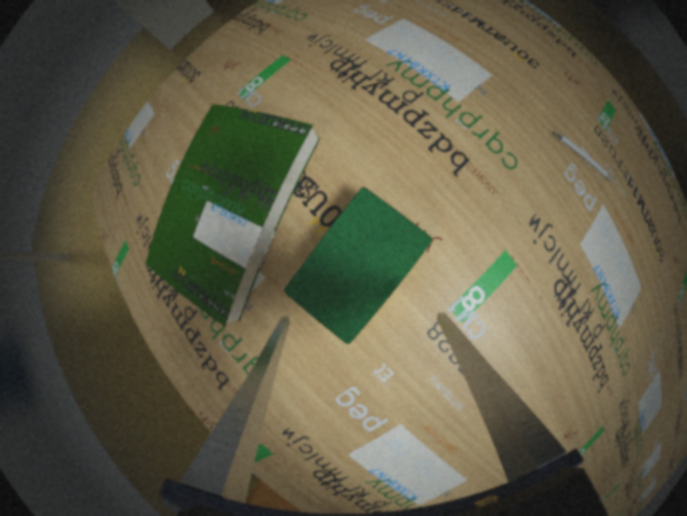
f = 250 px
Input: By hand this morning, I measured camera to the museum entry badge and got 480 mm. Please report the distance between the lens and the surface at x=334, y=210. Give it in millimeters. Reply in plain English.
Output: I'd estimate 216 mm.
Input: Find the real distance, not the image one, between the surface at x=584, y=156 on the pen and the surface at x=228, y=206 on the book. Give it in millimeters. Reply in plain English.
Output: About 377 mm, straight-line.
